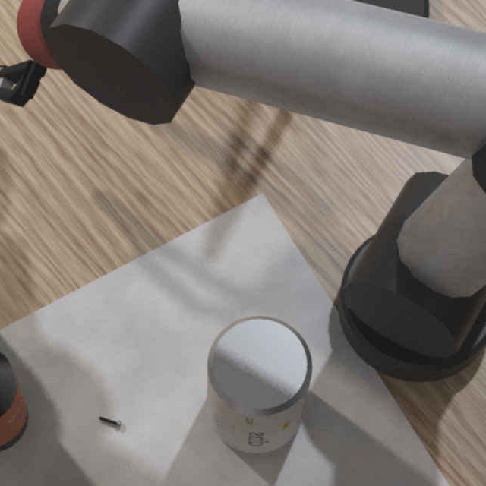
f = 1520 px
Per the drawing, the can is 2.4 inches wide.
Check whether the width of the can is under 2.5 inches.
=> Yes
